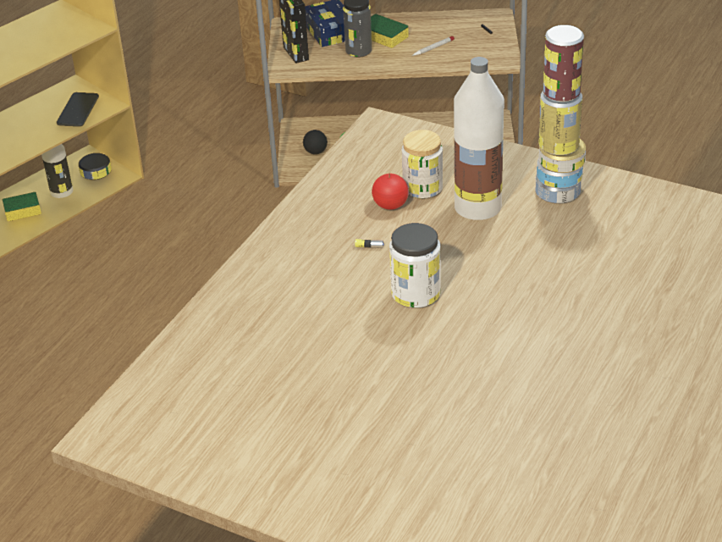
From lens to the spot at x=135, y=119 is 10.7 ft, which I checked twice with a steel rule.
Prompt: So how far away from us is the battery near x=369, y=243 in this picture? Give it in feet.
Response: 6.8 ft.

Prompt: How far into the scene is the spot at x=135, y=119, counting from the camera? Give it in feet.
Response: 10.7 ft.

